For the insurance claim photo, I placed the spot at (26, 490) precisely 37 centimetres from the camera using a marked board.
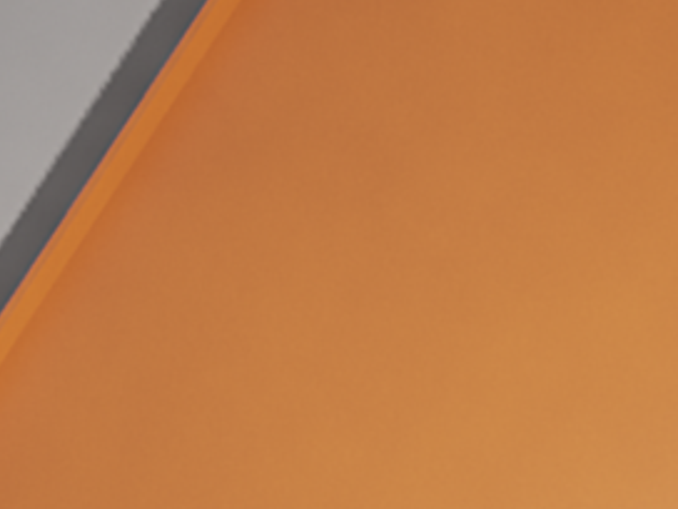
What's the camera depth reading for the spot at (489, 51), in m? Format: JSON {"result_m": 0.342}
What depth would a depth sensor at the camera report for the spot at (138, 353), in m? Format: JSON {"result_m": 0.364}
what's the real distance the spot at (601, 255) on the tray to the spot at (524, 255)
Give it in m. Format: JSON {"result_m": 0.021}
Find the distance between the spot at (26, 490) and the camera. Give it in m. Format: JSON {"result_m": 0.37}
